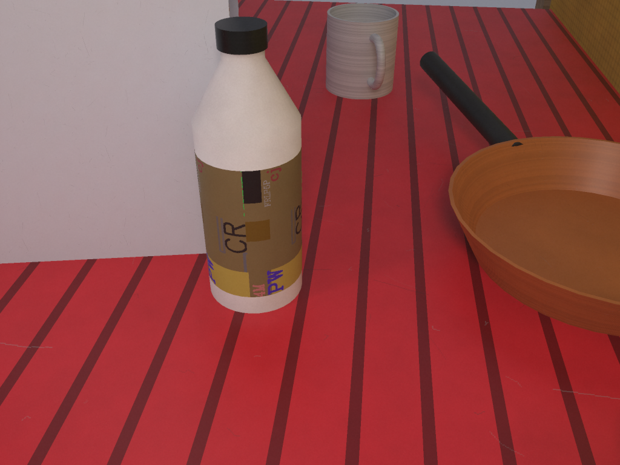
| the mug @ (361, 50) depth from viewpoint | 71.1 cm |
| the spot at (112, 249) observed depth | 47.4 cm |
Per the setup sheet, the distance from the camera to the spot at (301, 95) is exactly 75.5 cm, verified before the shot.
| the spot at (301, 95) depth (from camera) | 75.5 cm |
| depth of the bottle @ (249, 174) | 36.3 cm |
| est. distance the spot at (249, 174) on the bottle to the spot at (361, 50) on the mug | 40.2 cm |
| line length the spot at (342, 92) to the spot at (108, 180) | 38.4 cm |
